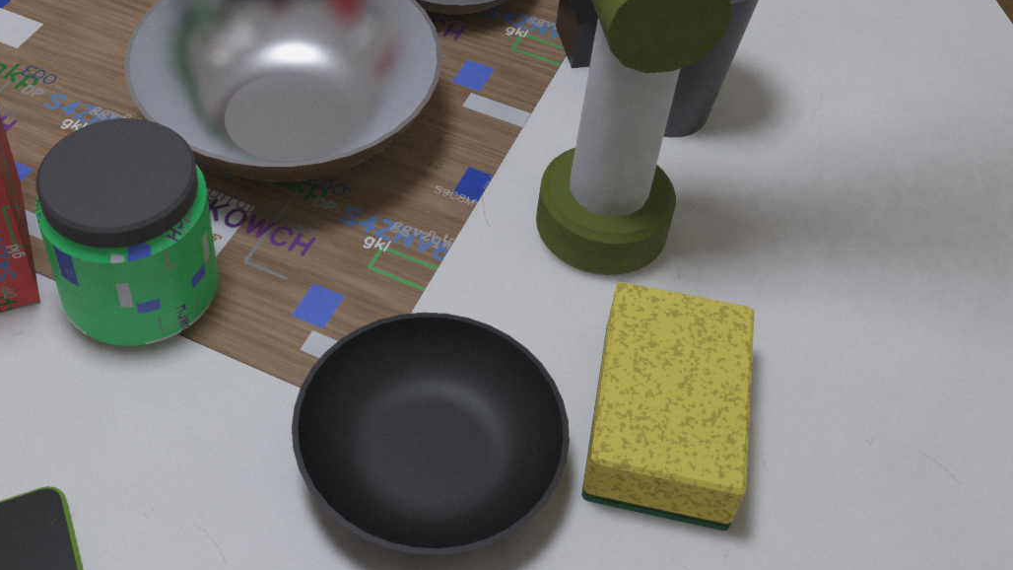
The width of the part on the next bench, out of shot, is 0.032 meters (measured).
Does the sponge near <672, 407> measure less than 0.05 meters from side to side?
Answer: no
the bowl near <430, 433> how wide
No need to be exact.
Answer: around 0.13 meters
